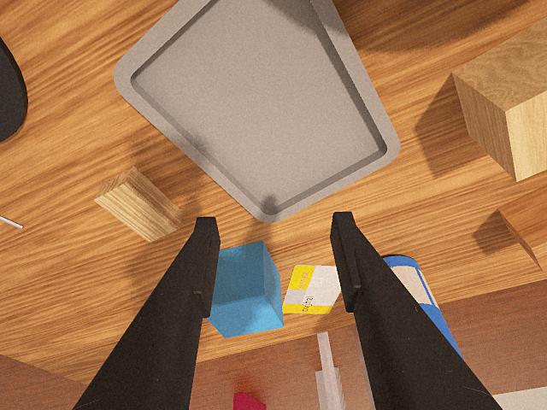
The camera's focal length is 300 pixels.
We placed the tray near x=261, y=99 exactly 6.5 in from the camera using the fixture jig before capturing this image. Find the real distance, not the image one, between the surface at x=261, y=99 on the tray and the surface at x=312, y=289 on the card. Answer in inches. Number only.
7.9
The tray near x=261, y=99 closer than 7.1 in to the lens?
Yes
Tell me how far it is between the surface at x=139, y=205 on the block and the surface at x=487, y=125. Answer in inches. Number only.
7.9
